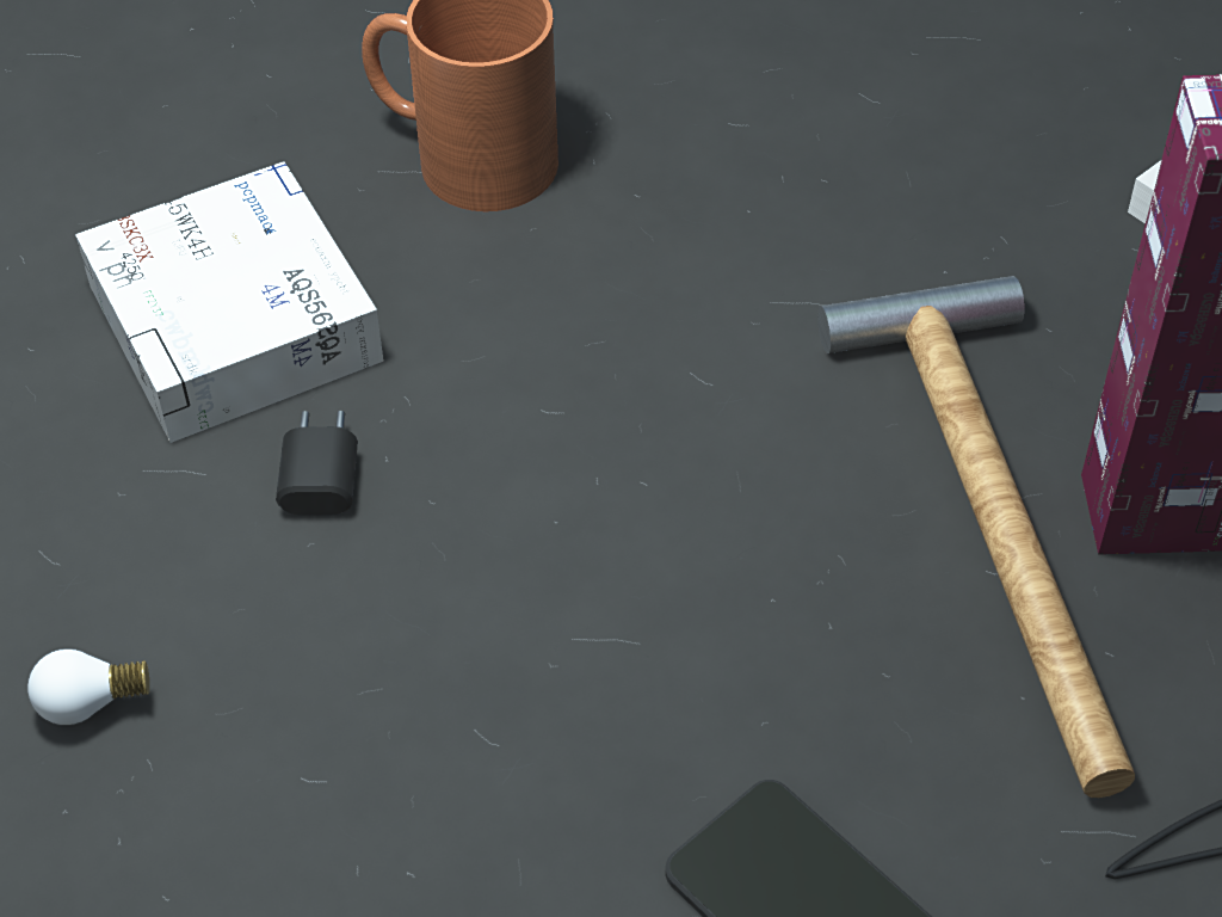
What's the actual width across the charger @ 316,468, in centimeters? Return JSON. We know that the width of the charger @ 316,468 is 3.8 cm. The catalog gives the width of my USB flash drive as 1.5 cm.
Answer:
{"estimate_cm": 3.8}
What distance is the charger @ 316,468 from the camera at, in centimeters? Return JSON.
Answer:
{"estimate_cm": 110.3}
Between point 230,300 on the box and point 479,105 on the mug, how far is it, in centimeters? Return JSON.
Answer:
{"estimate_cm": 17.5}
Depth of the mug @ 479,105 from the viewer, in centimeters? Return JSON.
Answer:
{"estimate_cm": 119.1}
